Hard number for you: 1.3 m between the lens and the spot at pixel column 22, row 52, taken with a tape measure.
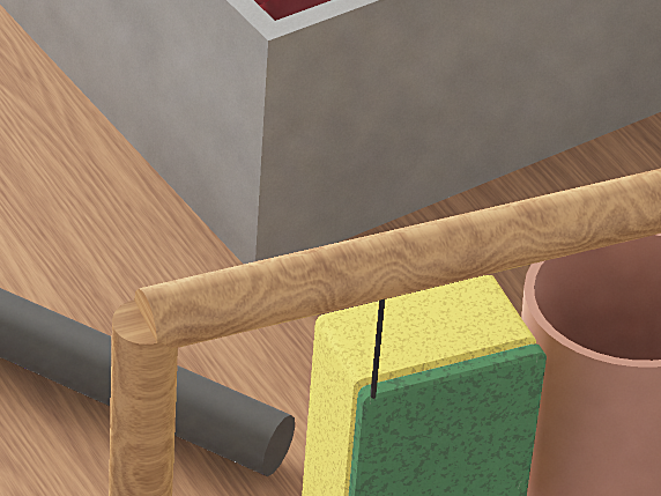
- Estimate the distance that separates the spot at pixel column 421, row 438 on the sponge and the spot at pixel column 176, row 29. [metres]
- 0.355 m.
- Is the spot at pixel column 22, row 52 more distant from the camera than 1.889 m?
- No.
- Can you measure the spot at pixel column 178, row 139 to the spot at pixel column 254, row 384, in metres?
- 0.117 m.
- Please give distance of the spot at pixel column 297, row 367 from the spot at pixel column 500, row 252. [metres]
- 0.351 m.
